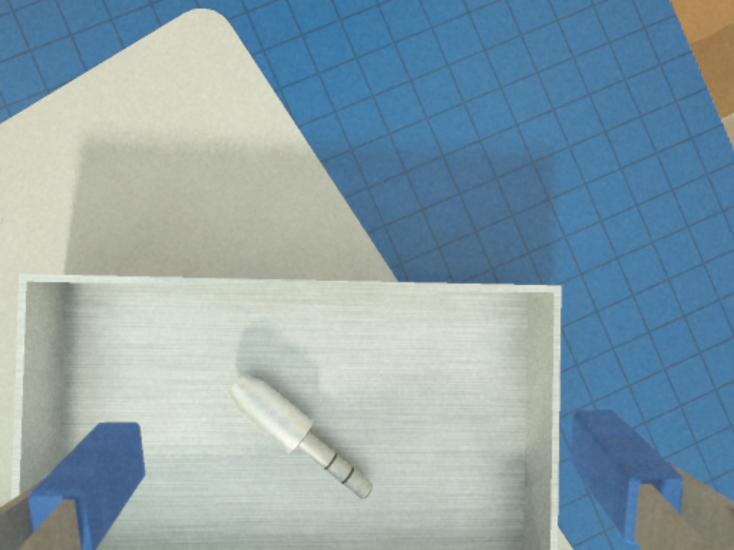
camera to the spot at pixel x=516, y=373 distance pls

19.5 cm

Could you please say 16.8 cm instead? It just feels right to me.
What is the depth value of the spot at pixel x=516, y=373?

19.5 cm

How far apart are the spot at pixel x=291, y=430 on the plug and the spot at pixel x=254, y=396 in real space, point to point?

1.7 cm

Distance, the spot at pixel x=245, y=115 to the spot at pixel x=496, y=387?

13.3 cm

